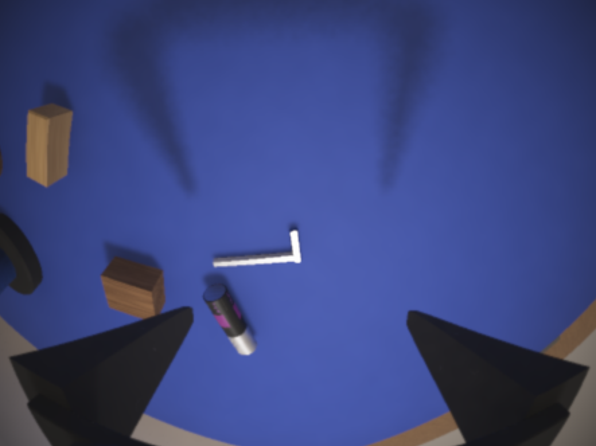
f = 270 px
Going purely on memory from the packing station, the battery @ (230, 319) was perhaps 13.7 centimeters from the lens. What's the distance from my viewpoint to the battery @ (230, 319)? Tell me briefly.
18 centimeters from the camera.
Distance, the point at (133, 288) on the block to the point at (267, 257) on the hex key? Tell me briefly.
Roughly 9.4 centimeters.
